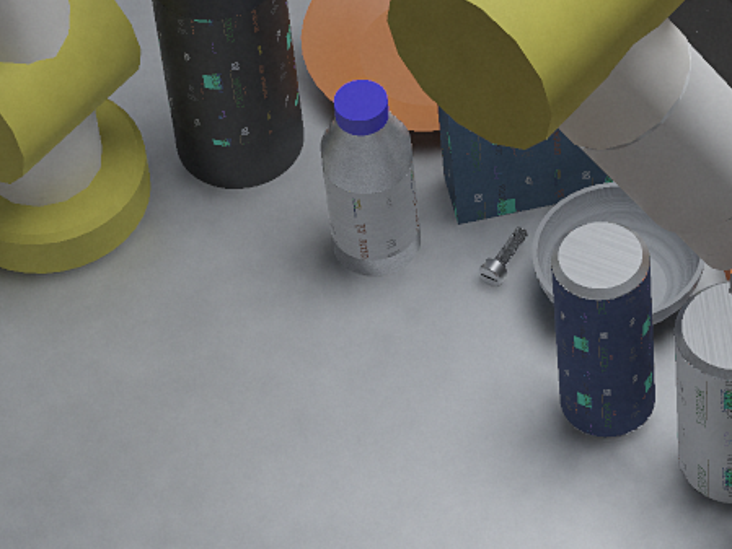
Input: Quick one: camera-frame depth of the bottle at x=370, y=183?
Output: The z-distance from the camera to the bottle at x=370, y=183 is 2.41 meters.
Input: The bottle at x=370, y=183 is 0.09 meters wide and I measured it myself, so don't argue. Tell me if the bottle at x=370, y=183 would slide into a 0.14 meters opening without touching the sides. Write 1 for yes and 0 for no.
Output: 1
